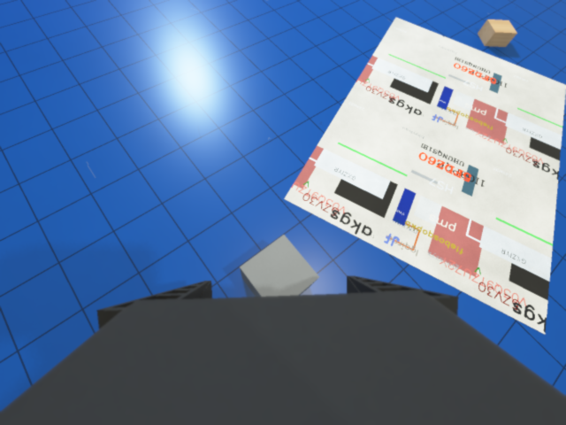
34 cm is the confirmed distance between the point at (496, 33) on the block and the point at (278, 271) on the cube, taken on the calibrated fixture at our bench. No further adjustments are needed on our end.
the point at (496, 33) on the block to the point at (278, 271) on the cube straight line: 34 cm
